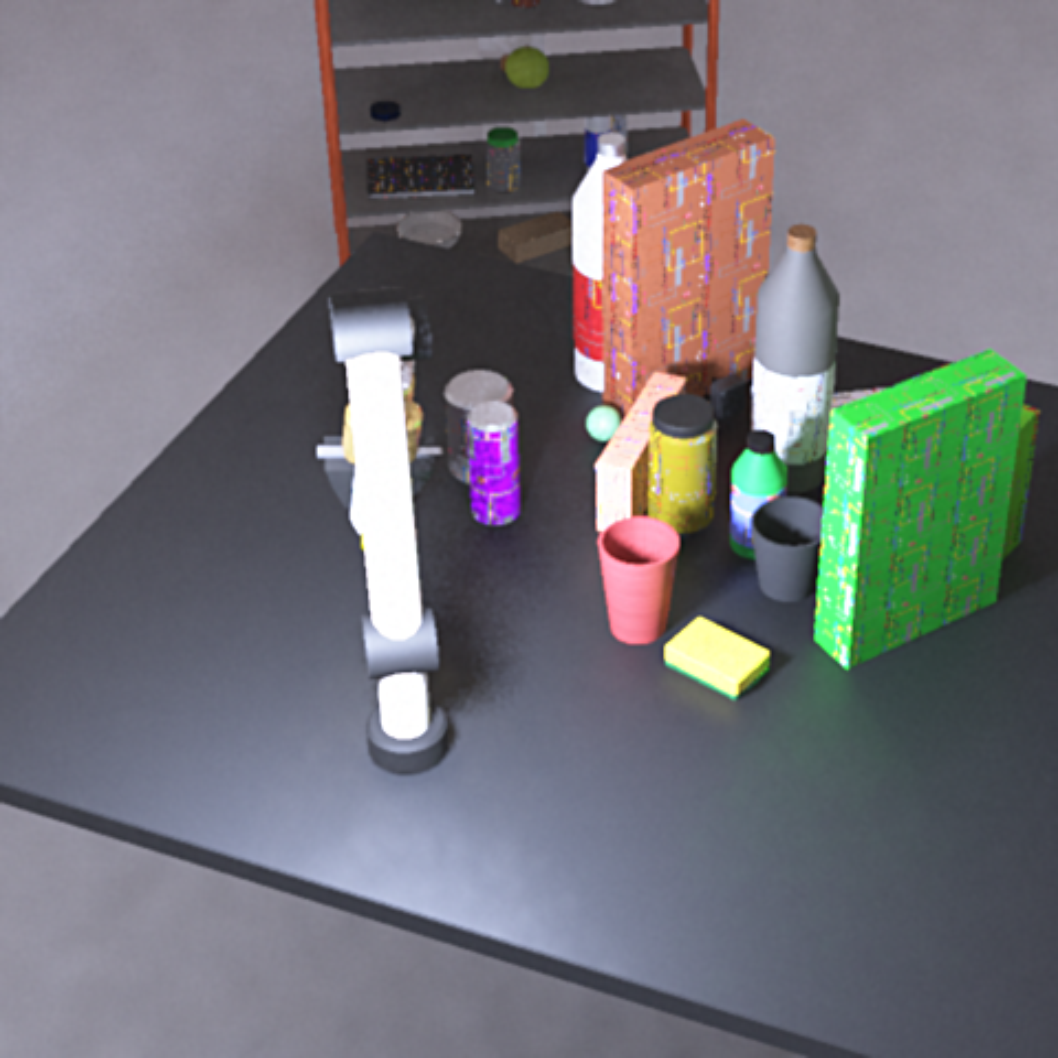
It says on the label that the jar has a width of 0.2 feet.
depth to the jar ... 6.7 feet
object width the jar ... 0.2 feet
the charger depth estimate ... 7.4 feet
